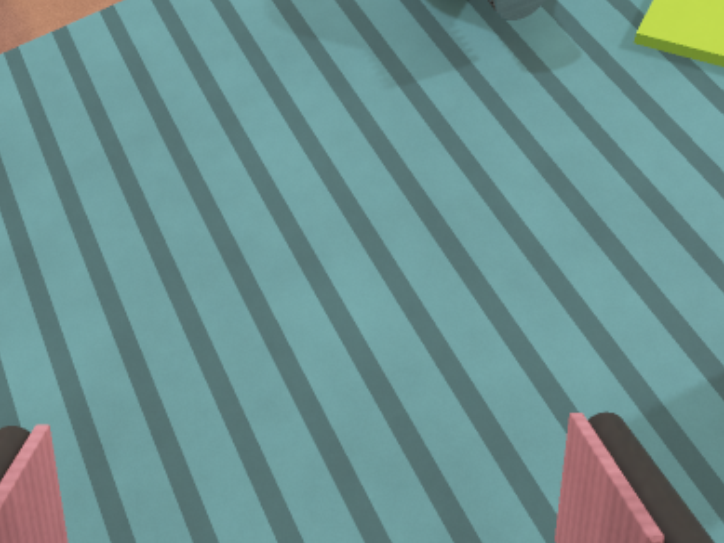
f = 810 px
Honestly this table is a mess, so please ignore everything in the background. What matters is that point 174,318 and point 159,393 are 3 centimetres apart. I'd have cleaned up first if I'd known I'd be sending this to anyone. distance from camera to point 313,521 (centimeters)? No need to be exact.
25 centimetres.

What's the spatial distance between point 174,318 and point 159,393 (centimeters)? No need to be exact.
3 centimetres.

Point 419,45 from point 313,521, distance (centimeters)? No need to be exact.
21 centimetres.

